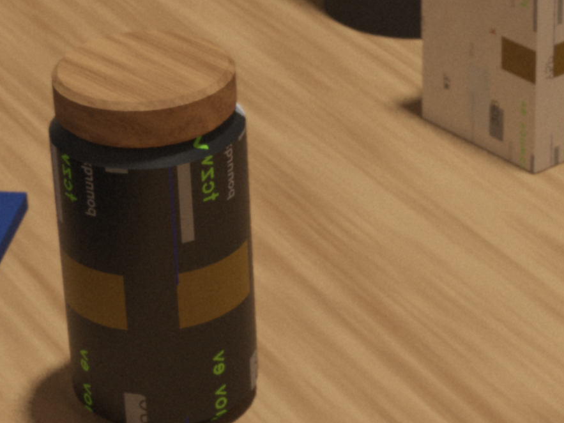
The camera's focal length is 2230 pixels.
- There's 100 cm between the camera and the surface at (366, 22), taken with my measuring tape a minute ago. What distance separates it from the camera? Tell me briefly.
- 100 cm.
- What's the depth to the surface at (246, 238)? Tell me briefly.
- 71.1 cm.
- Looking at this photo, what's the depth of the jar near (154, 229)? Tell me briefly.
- Depth: 68.4 cm.
